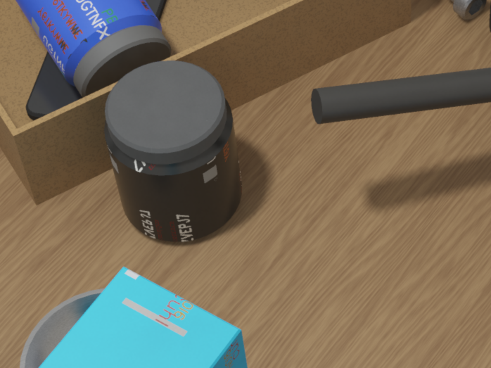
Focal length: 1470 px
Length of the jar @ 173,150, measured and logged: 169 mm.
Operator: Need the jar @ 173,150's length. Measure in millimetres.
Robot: 169 mm
